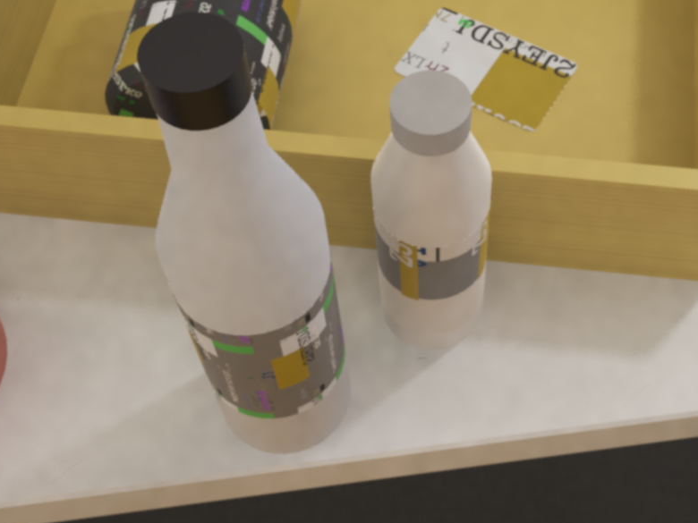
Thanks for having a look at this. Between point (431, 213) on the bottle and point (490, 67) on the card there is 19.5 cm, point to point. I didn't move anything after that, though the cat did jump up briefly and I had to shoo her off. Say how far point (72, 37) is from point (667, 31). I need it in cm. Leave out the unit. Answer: 31.8
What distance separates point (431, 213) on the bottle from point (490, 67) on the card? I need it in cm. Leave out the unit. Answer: 19.5
